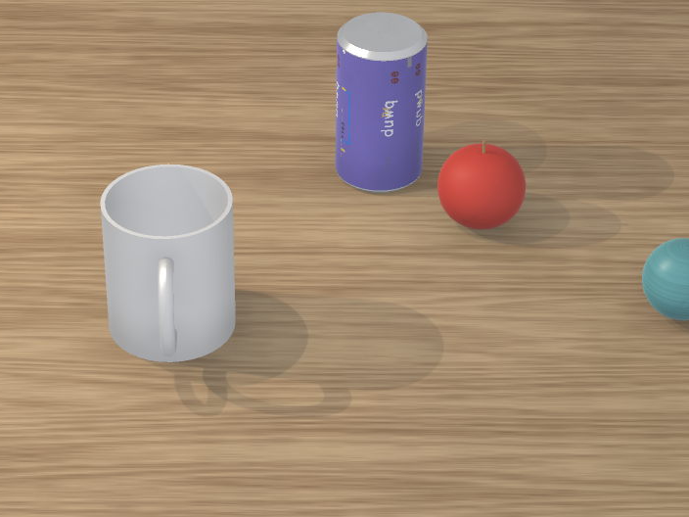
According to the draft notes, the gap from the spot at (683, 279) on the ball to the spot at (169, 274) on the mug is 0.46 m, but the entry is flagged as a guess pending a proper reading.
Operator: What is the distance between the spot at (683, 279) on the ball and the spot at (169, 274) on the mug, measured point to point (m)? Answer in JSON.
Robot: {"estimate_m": 0.35}
